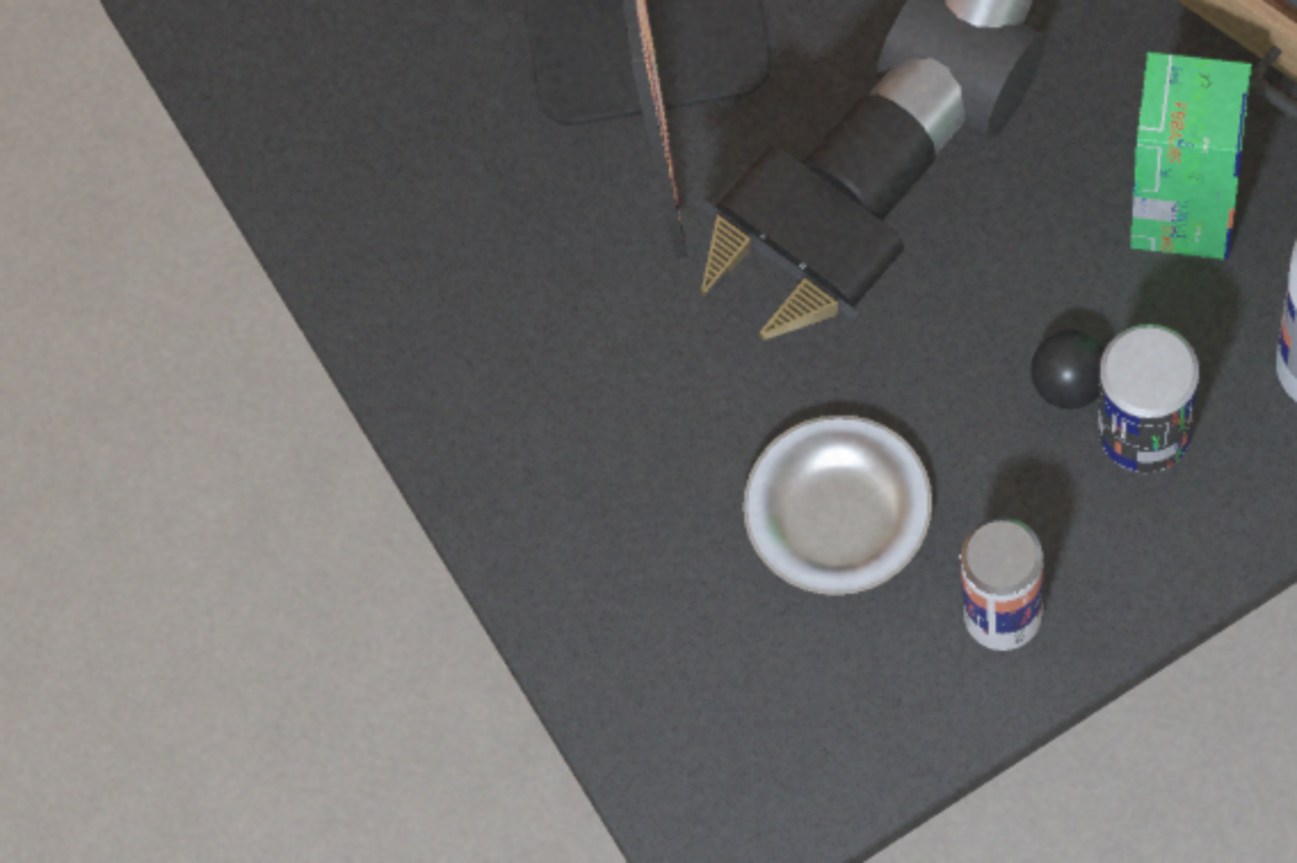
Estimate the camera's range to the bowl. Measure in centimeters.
About 264 centimetres

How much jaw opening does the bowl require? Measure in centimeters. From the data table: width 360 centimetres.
360 centimetres can't be right. It looks like about 13 centimetres.

